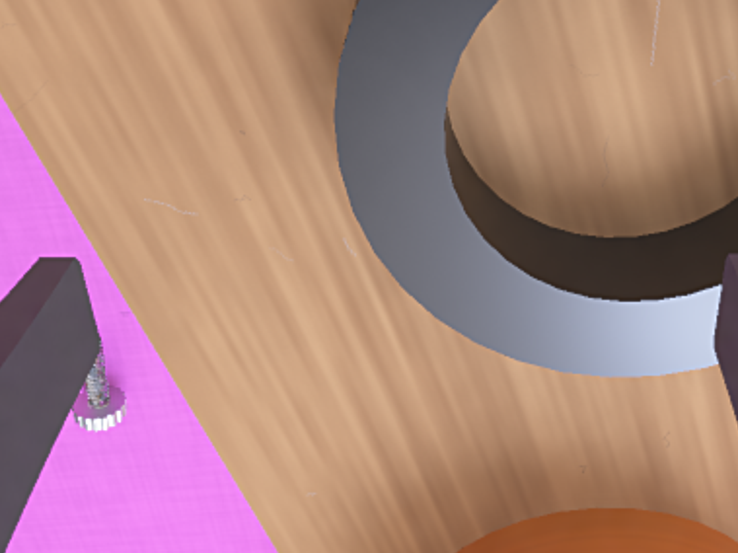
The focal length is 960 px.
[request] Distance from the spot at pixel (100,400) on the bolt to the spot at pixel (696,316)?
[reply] 137mm.
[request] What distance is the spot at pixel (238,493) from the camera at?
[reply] 262mm.
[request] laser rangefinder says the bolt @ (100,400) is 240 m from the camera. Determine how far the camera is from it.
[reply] Roughly 235mm. The 240 m figure must have the wrong number or unit.
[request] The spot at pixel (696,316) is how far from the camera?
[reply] 190mm.
